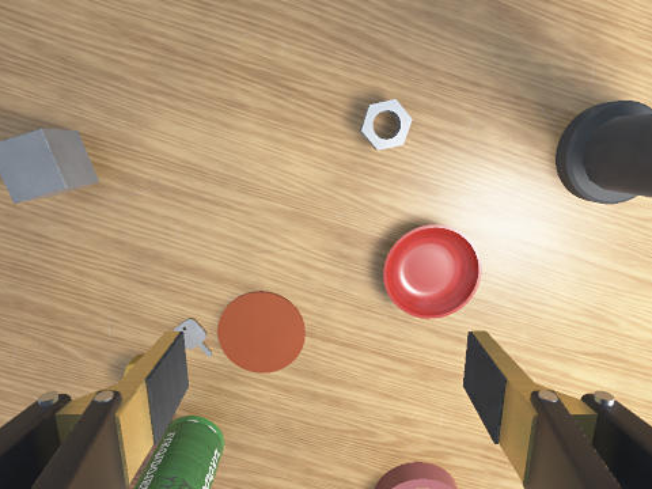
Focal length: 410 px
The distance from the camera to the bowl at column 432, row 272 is 15.8 inches.
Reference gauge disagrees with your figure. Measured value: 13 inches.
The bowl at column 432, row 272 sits 13 inches from the camera.
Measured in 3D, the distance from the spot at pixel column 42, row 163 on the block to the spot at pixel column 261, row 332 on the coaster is 7.7 inches.
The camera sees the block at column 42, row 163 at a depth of 10.6 inches.
